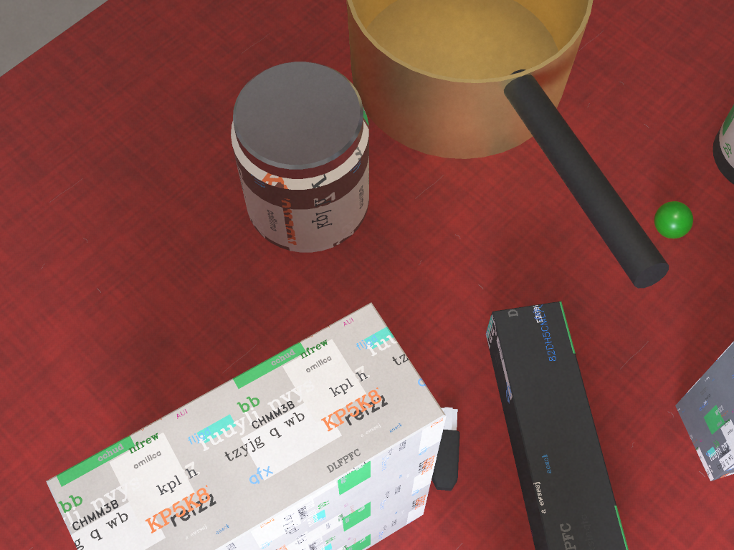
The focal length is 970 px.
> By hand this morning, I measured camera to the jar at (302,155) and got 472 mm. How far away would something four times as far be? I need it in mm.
1888
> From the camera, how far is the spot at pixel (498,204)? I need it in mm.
563
